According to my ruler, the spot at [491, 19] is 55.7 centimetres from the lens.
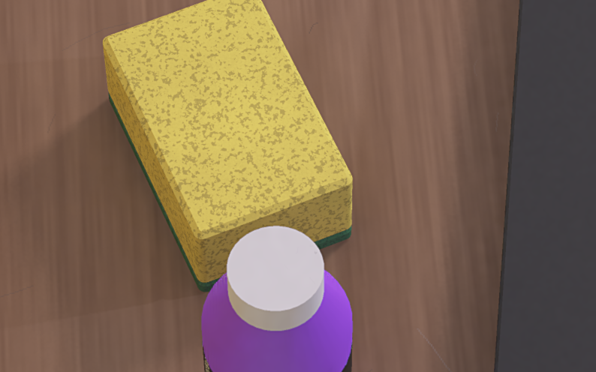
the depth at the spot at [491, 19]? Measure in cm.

55.7 centimeters.

